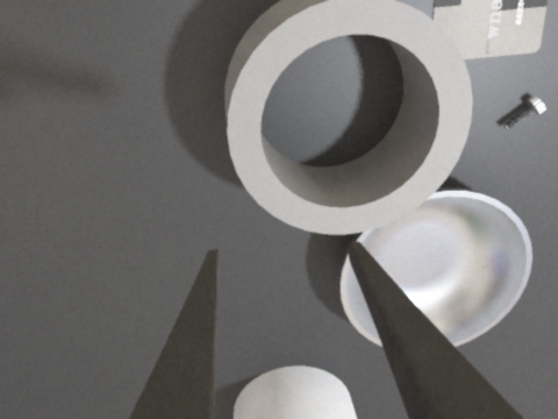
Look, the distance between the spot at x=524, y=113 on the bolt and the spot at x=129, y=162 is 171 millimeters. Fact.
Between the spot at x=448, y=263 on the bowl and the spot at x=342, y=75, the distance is 109 millimeters.
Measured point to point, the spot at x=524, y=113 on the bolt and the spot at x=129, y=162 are 171 millimeters apart.
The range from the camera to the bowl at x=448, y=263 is 275 millimeters.
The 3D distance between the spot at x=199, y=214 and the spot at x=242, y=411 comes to 113 millimeters.
